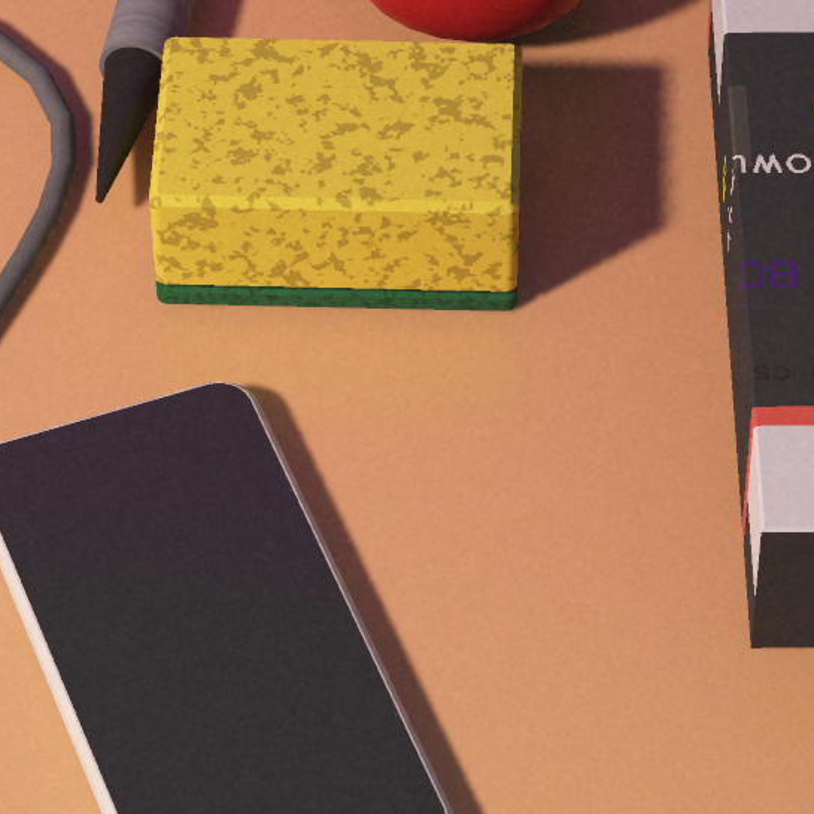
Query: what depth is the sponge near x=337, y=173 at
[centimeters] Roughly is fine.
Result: roughly 101 centimetres
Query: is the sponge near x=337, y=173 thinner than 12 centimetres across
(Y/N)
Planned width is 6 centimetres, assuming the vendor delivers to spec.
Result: Y
